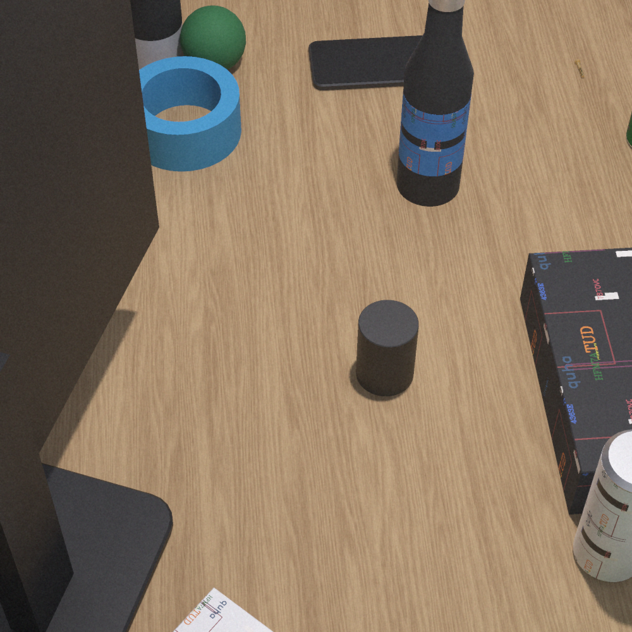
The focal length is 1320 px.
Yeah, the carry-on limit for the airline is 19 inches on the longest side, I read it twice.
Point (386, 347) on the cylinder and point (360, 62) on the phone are 16 inches apart.
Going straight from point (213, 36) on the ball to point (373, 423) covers 18 inches.
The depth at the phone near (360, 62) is 53 inches.
